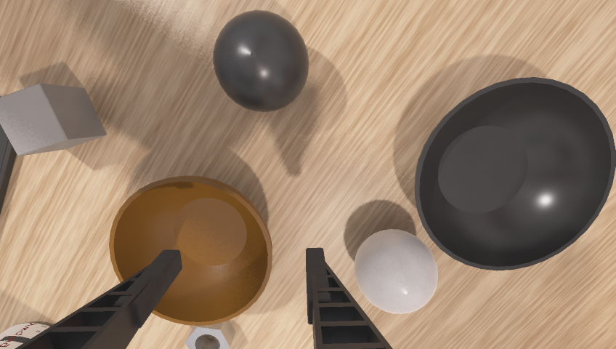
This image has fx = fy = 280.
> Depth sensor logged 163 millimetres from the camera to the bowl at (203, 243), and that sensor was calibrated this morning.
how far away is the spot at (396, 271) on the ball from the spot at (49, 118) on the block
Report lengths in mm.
172 millimetres
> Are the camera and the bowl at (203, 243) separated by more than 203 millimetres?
no
